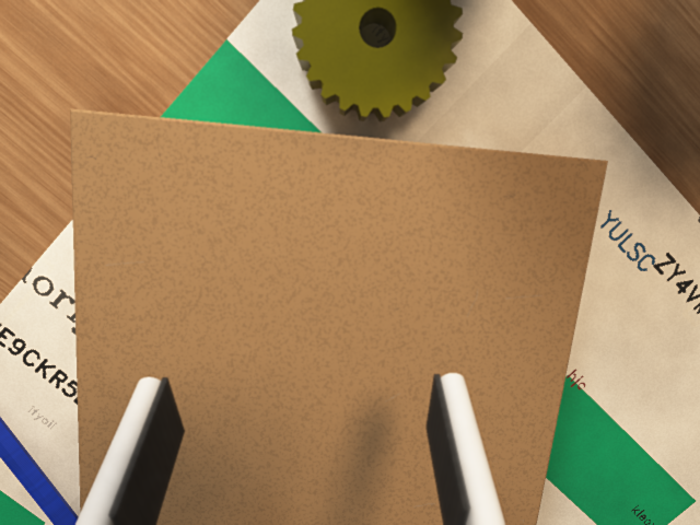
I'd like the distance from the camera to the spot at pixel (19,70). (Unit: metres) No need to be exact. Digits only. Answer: 0.17
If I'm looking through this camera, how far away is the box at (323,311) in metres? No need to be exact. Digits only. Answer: 0.16
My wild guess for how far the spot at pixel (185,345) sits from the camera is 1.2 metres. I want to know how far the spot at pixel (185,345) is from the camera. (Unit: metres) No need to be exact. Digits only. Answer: 0.17
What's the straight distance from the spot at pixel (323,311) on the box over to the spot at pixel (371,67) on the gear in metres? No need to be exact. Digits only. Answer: 0.08
